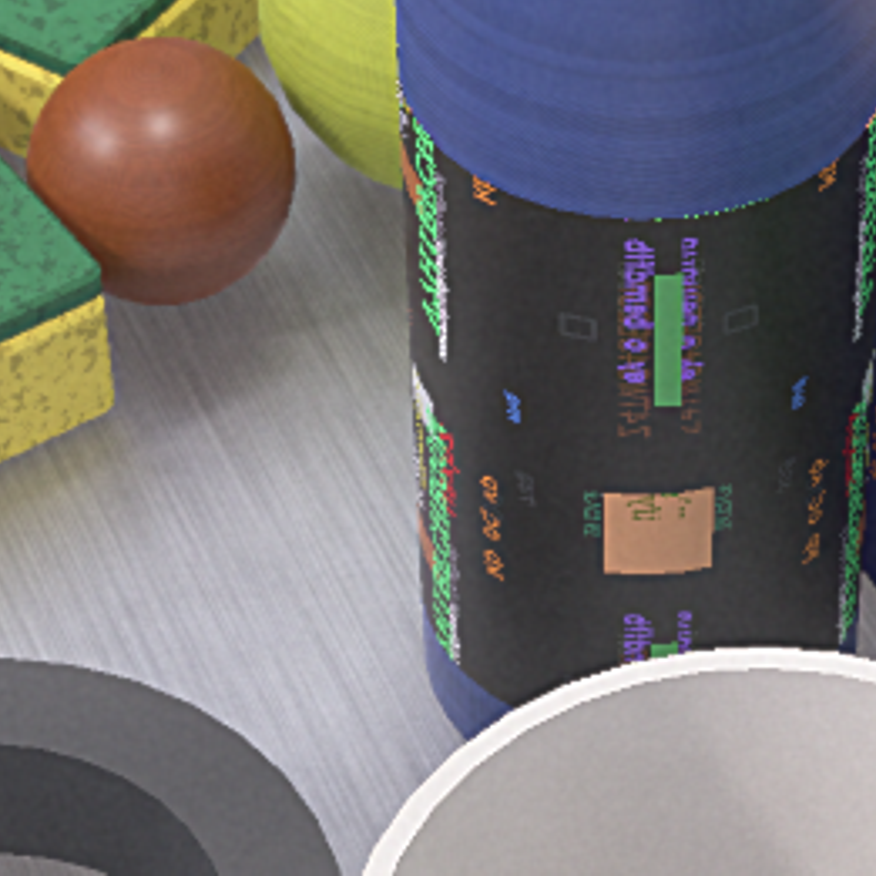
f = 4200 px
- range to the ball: 648 mm
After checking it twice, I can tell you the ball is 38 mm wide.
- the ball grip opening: 38 mm
